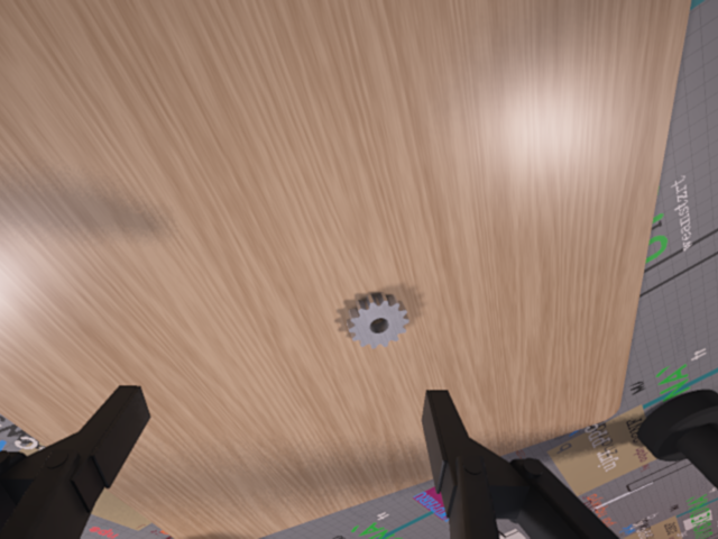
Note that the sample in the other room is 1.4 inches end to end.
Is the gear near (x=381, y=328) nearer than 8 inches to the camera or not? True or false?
false
